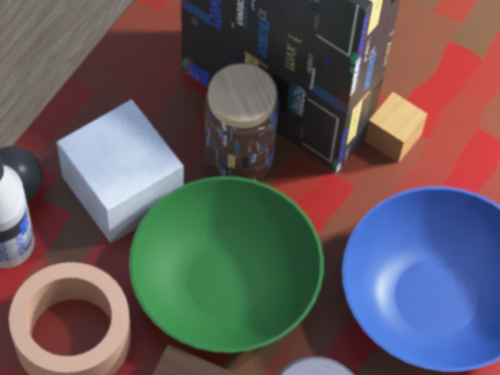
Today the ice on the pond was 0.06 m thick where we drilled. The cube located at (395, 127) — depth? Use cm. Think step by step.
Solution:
Actual size ≈ 4.7 cm
Opposite edges: (375, 113), (415, 140)
Apparent size = √((415 − 375)² + (140 − 113)²) = 48 px
Focal length ≈ 1440 px
Depth = focal length × actual size / apparent size = 1440 × 4.7 / 48 = 141.0 cm
